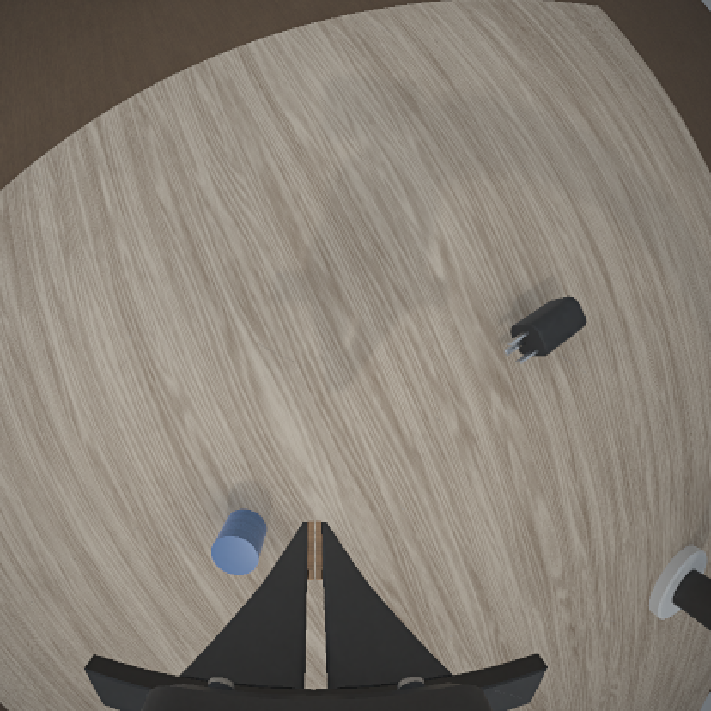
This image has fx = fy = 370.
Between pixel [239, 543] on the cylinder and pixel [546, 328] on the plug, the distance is 8.4 inches.
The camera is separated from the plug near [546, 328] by 7.8 inches.
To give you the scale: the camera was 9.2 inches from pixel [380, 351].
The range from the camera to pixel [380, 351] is 9.2 inches.
